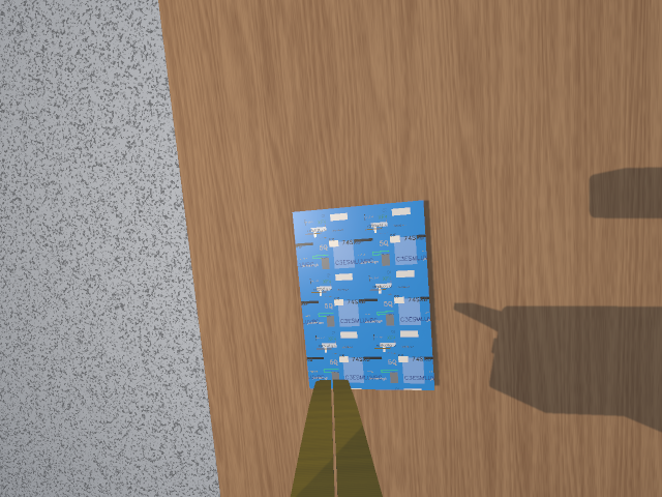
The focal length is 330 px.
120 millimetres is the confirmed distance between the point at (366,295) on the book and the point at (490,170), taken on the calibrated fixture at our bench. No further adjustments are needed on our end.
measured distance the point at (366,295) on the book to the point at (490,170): 120 millimetres
